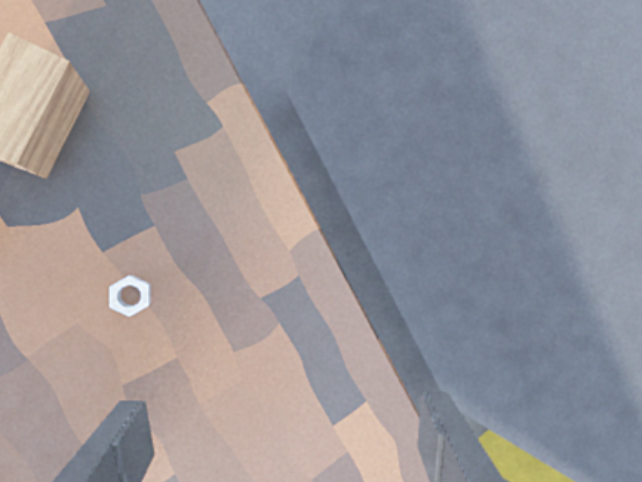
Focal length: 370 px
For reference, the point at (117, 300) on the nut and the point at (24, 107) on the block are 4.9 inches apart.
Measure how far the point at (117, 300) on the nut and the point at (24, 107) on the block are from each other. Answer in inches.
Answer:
4.9 inches
